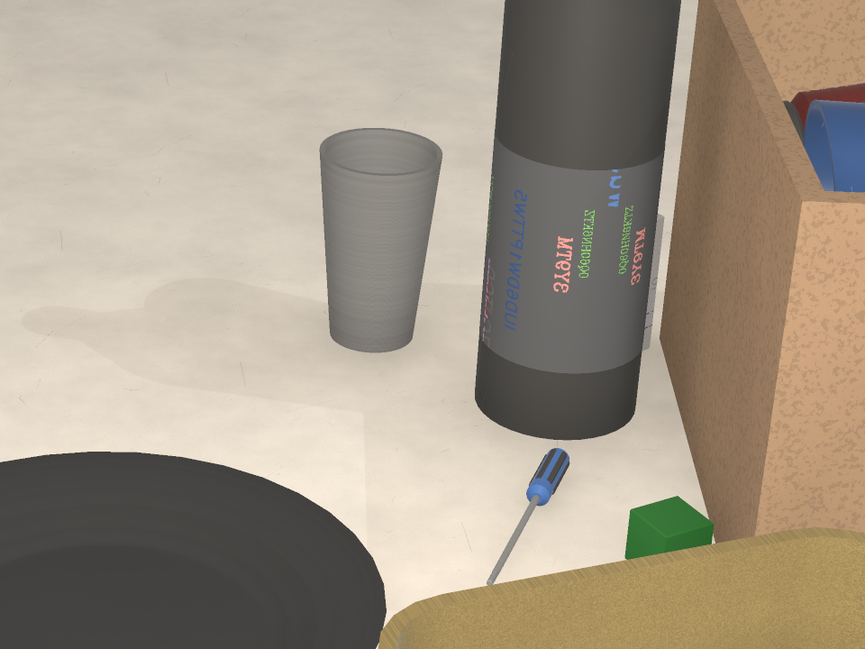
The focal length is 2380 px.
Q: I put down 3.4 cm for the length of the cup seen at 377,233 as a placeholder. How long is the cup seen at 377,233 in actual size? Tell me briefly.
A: The span of the cup seen at 377,233 along its longest direction is 12.5 cm.
